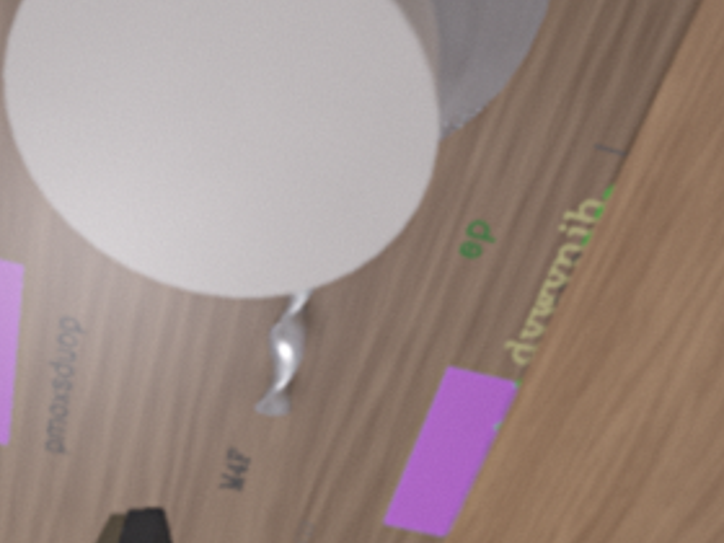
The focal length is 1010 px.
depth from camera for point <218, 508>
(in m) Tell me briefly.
0.293 m.
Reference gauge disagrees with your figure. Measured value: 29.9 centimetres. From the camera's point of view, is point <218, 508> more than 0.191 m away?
Yes.
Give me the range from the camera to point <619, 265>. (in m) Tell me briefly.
1.297 m.
